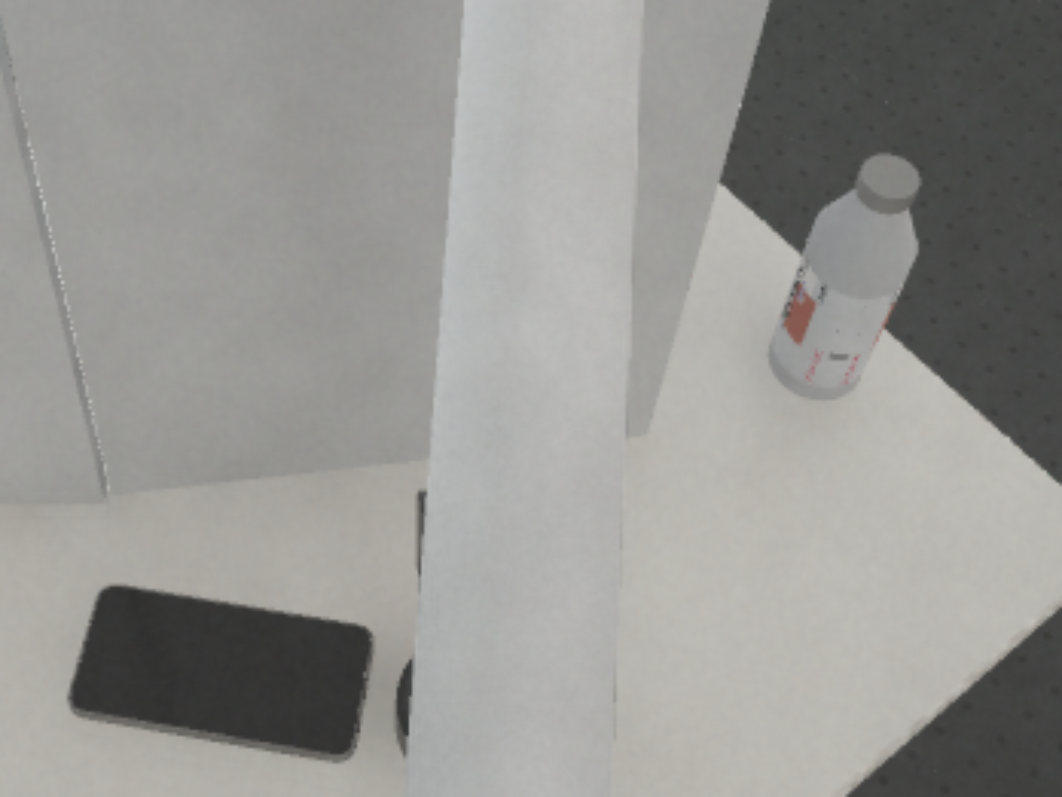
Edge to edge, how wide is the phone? 71 millimeters
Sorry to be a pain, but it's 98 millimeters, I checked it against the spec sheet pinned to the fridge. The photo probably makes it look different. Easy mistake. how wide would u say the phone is 98 millimeters
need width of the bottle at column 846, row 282 73 millimeters
